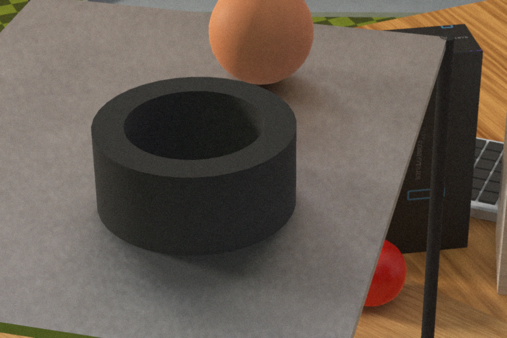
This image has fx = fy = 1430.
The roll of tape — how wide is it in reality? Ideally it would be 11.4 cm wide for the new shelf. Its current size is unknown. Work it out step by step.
Distance ≈ 76.5 cm
Endpoints: (94, 166), (296, 166)
Size in pixels = 296 − 94 = 202 px
Real size = distance × size in pixels ÷ focal length = 76.5 × 202 ÷ 1430 = 10.8 cm
